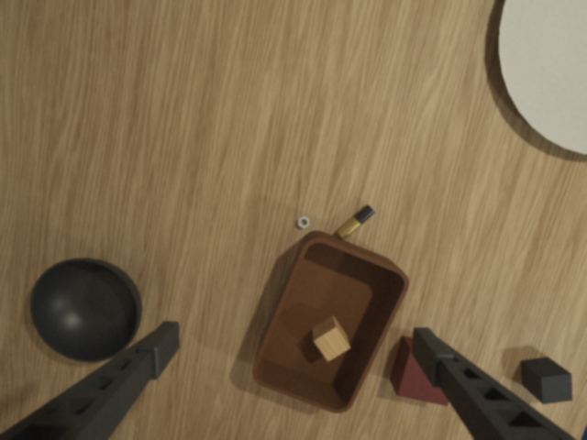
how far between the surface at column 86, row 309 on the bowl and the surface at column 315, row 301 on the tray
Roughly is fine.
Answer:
approx. 30 cm
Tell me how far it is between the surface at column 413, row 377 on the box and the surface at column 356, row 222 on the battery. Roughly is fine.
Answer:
approx. 20 cm
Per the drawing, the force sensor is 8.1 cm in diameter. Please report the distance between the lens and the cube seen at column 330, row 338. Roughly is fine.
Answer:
approx. 38 cm
